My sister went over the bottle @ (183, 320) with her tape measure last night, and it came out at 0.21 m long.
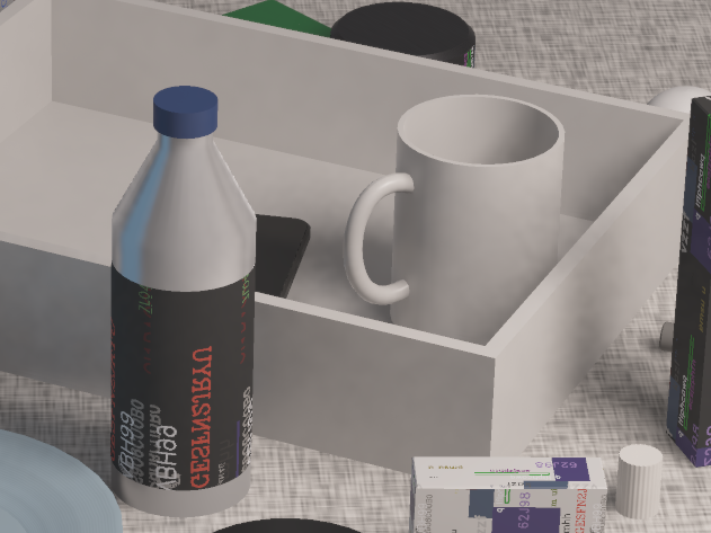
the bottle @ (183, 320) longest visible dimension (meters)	0.21
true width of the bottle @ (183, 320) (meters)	0.07
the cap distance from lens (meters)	1.9
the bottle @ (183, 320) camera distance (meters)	1.86
